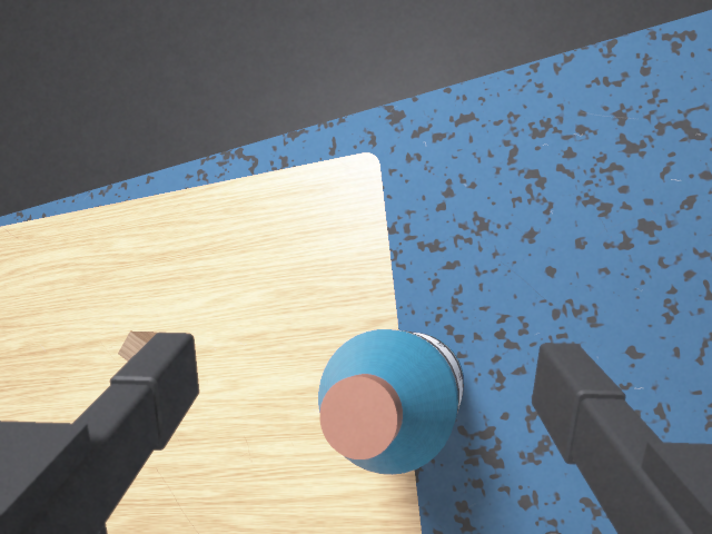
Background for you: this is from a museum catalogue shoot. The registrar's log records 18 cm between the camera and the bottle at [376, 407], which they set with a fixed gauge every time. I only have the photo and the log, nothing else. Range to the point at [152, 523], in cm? 39.1 cm
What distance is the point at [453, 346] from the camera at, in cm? 35.1 cm
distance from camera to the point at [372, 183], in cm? 38.7 cm
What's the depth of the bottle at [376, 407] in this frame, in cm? 18 cm
